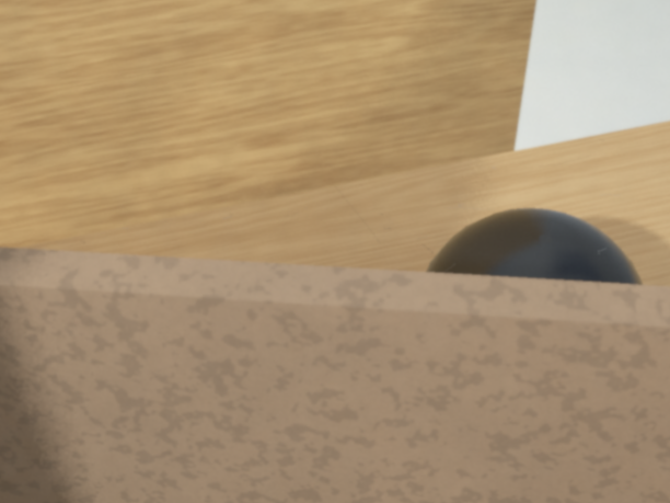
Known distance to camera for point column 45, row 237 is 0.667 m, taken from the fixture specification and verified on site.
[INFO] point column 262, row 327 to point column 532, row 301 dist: 0.035 m
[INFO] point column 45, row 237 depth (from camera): 0.667 m
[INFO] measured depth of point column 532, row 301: 0.118 m
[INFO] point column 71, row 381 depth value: 0.135 m
